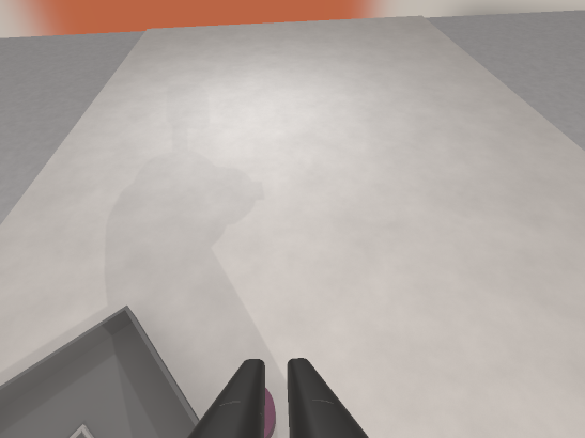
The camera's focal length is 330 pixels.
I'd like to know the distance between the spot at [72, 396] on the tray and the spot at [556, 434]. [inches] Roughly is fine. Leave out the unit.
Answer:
18
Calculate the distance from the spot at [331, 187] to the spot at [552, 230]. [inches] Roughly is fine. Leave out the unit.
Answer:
12
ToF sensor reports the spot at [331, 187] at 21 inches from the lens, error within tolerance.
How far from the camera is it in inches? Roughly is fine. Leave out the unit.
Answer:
21
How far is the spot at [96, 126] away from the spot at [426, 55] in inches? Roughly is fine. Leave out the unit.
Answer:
34
